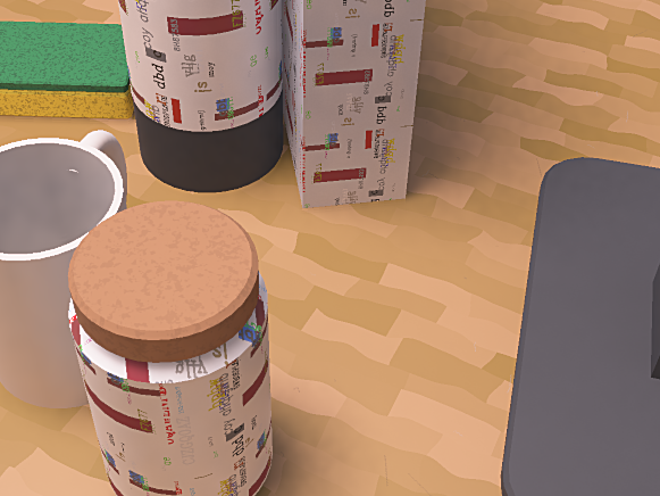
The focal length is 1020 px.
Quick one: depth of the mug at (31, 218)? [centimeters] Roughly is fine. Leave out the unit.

43

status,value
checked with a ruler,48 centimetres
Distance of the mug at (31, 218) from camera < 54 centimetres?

yes

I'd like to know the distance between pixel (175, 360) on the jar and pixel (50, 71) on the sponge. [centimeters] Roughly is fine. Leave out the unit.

32

